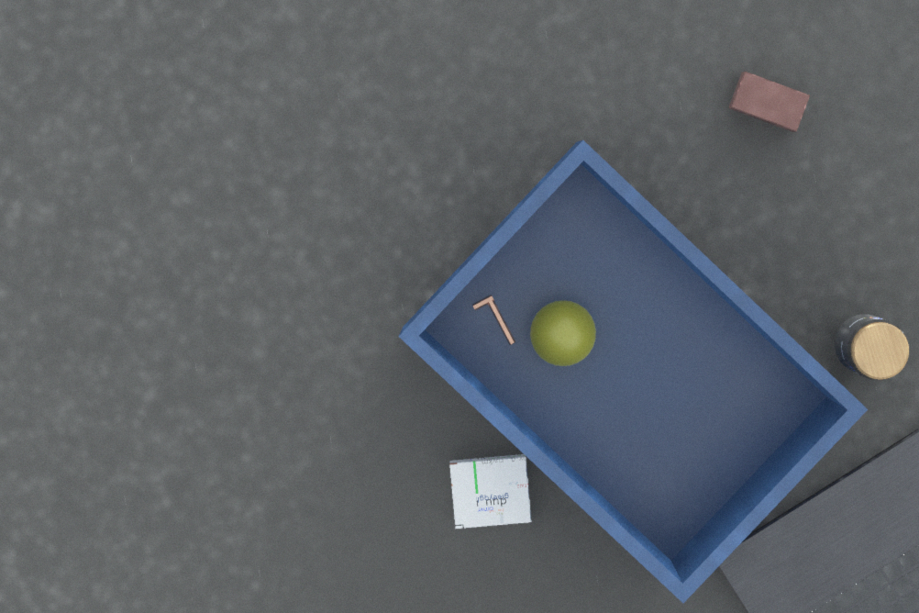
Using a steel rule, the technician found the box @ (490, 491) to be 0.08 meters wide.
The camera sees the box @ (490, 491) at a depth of 3.07 meters.
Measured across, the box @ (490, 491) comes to 0.08 meters.
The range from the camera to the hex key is 3.08 meters.
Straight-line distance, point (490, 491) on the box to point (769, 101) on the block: 0.51 meters.
